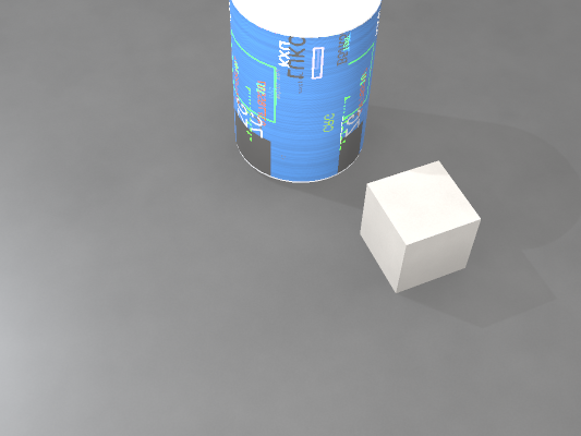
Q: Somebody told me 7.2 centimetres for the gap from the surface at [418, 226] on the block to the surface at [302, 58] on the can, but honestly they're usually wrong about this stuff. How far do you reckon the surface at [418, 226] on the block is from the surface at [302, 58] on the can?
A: Straight line: 9.6 centimetres.
